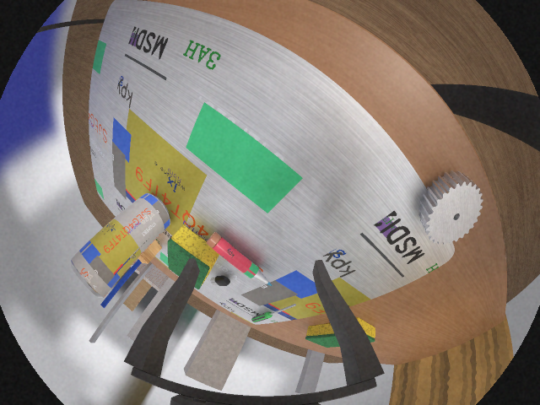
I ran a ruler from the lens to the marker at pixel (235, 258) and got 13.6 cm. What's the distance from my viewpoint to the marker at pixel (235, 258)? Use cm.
13.6 cm
